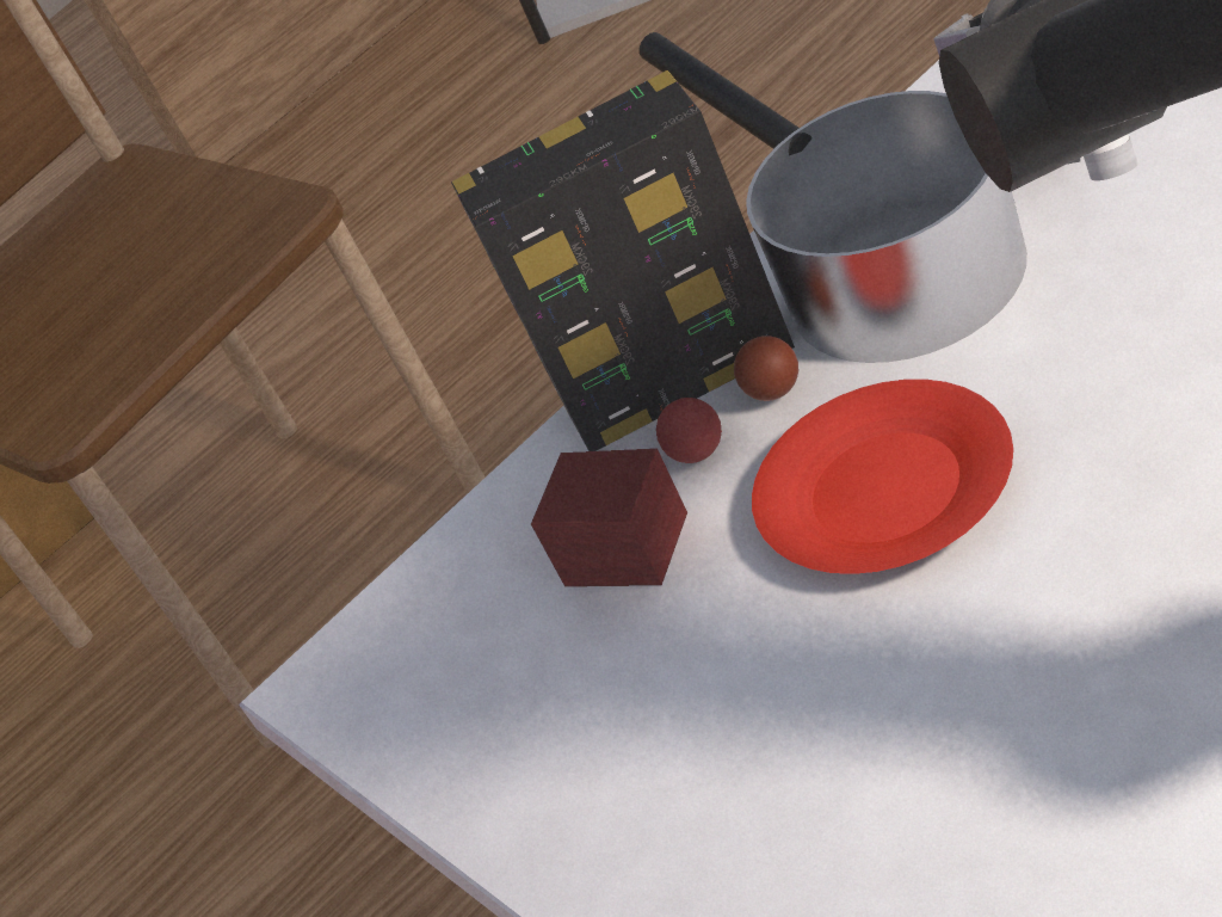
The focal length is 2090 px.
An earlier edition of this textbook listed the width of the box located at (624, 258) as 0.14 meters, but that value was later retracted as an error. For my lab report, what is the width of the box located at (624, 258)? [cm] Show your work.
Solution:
Depth ≈ 134.0 cm
Endpoints: (519, 317), (738, 206)
Size in the image = √((738 - 519)² + (317 - 206)²) = 246 px
True size = depth · size in the image / focal length = 134.0 · 246 / 2090 = 15.8 cm
